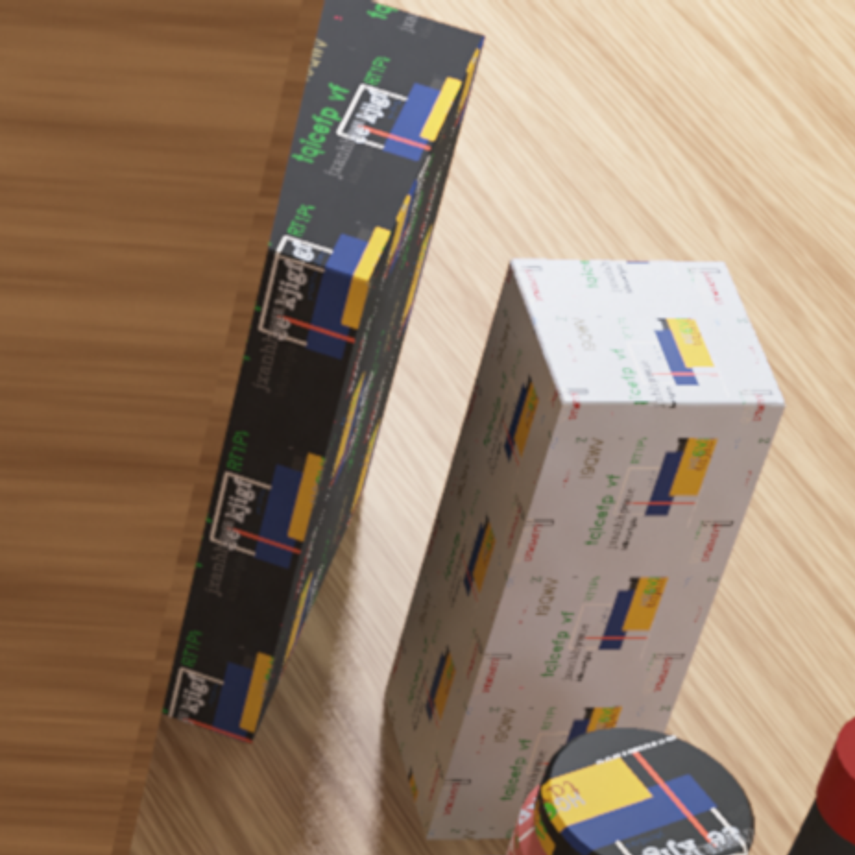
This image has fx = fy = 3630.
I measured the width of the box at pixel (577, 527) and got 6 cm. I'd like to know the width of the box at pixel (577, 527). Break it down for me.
True span ≈ 6.0 cm, as given
Answer: 6.0 cm
